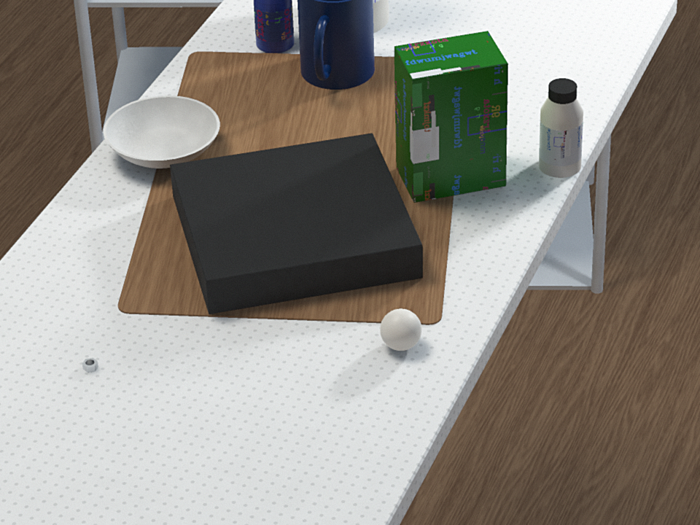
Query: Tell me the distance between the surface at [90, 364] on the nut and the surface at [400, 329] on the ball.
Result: Straight line: 30 cm.
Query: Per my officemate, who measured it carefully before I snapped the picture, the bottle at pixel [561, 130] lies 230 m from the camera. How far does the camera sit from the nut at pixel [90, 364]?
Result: It's about 210 cm away.
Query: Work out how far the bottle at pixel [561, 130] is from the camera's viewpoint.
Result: Roughly 229 cm. The 230 m figure must have the wrong number or unit.
